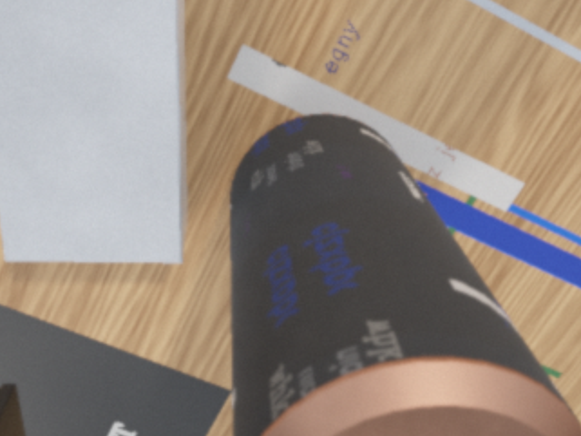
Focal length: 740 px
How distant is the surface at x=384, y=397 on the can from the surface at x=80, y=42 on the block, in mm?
119 mm

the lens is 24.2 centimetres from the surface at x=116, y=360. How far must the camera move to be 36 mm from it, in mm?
206 mm

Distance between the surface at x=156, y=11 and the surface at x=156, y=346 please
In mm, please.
114 mm

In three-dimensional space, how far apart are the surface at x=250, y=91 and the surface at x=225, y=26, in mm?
19 mm

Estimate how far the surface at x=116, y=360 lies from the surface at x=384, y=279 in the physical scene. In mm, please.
150 mm

